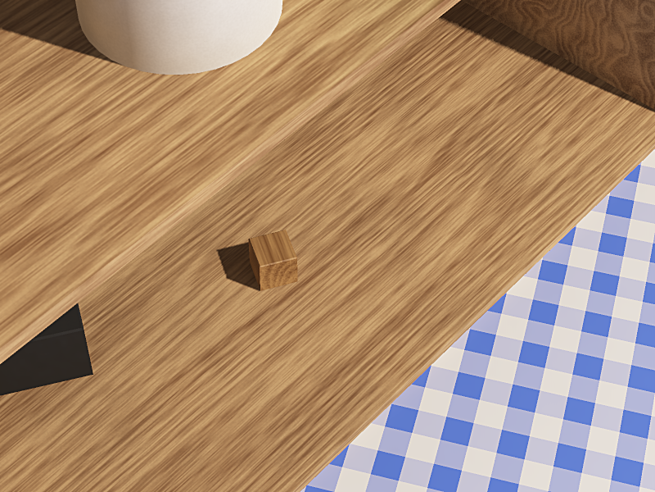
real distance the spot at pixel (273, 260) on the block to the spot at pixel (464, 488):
0.131 m.
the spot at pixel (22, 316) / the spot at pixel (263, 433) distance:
0.238 m.
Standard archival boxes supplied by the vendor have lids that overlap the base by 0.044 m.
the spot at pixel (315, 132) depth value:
0.723 m.
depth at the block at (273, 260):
0.648 m.
